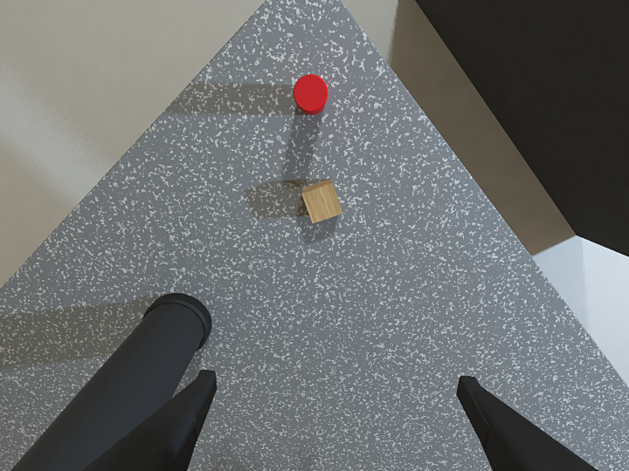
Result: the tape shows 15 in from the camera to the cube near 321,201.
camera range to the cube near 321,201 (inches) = 15
